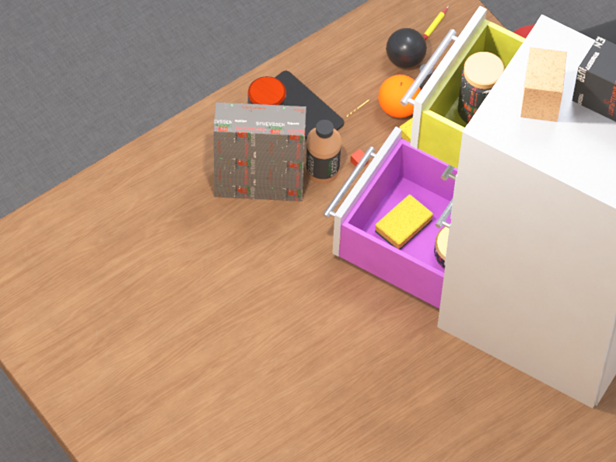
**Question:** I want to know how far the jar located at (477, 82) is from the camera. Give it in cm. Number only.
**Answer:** 420

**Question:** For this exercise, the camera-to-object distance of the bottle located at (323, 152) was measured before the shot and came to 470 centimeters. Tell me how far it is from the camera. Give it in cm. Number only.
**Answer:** 470

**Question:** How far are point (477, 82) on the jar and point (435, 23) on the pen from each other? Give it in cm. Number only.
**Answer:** 77

